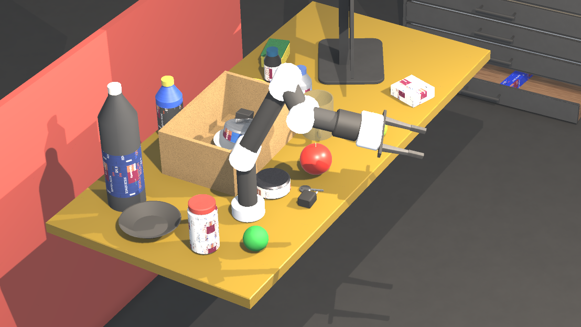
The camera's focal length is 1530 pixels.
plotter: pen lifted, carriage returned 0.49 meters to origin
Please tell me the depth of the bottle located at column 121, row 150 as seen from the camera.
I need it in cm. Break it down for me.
Actual span ≈ 8.7 cm
Edge pixels: (101, 148), (140, 144)
Apparent span = sqrt((140 - 101)^2 + (148 - 144)^2) = 39 px
Depth = focal length * actual span / apparent span = 1530 * 8.7 / 39 = 341.3 cm
